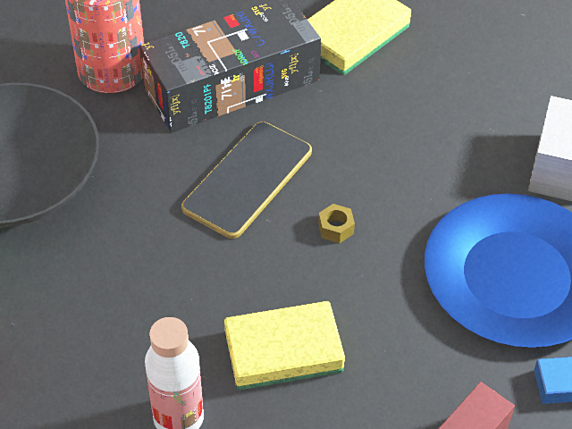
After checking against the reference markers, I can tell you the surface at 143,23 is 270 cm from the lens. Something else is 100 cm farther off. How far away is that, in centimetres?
370
